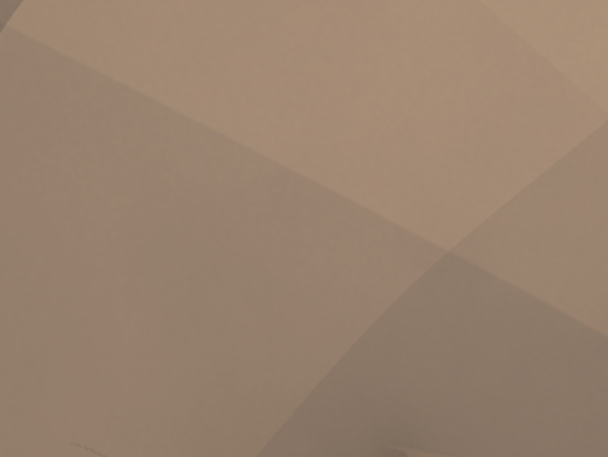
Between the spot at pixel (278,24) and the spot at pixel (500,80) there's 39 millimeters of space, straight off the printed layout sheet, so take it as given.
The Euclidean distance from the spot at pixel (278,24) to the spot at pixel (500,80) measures 39 millimeters.
